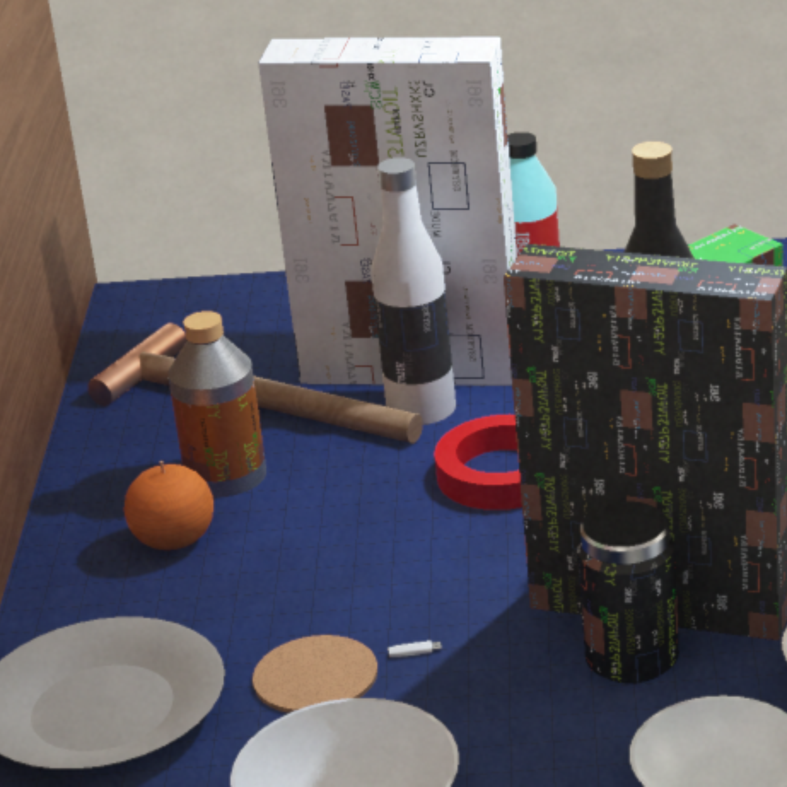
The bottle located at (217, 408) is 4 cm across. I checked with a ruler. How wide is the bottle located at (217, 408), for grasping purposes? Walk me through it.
Real span ≈ 4.0 cm, as given
There's nothing to calculate: the width is 4.0 cm.
